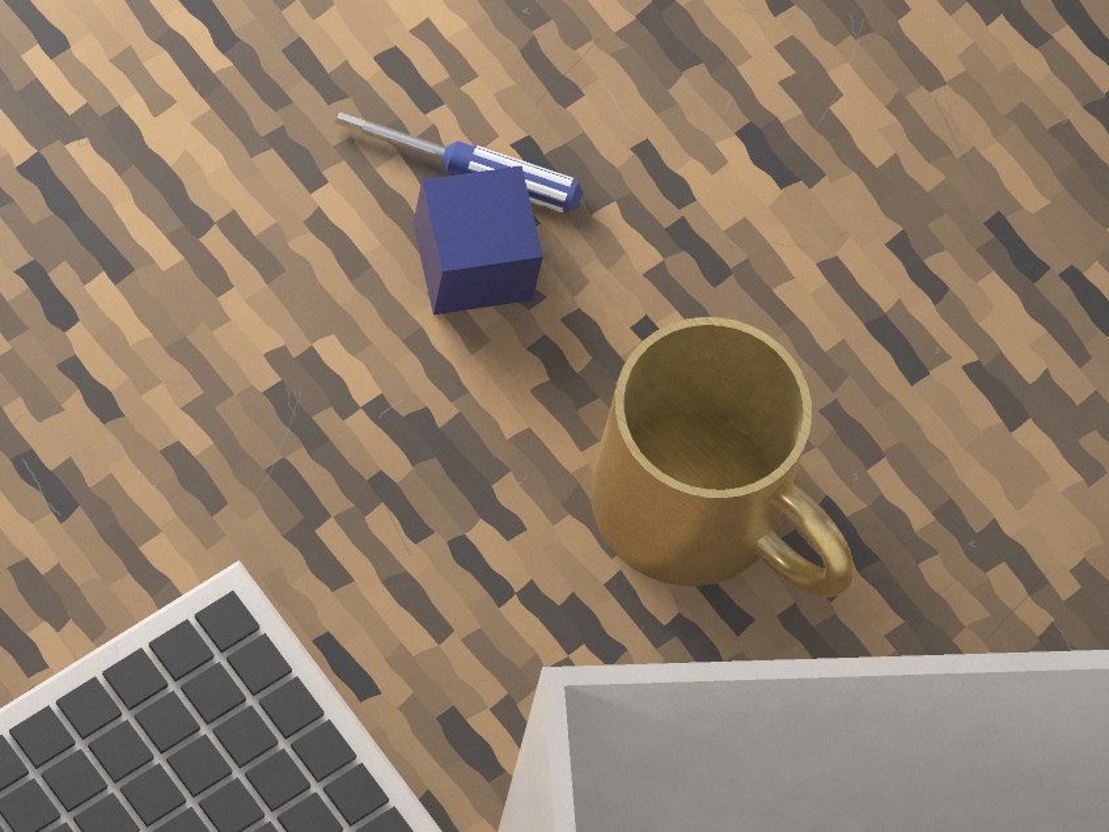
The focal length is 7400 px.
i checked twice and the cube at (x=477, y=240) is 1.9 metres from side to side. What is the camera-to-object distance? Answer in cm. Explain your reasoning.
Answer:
1.9 metres can't be right, so I'll go by the picture.
True size ≈ 4.2 cm
Edges: (419, 248), (535, 231)
Apparent size = √((535 − 419)² + (248 − 231)²) = 117 px
Distance from the camera = focal length × true size ÷ apparent size = 7400 × 4.2 ÷ 117 = 265.6 cm
